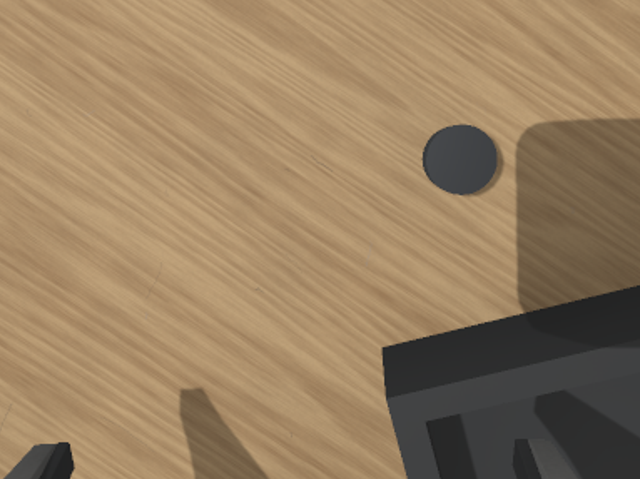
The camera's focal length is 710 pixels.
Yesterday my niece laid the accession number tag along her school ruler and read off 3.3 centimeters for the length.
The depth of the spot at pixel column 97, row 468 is 18.8 centimeters.
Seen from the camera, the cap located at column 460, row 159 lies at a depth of 15.9 centimeters.
